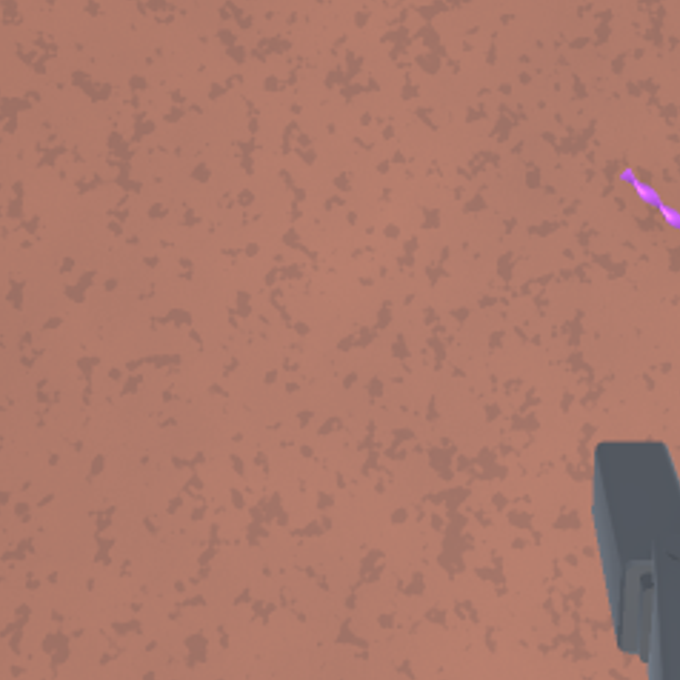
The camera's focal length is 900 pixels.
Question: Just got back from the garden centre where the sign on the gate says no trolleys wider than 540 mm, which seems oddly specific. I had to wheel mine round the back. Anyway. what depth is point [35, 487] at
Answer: I'd estimate 213 mm.

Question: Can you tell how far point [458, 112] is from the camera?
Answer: Roughly 202 mm from the viewpoint.

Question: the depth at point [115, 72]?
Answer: Approximately 208 mm.

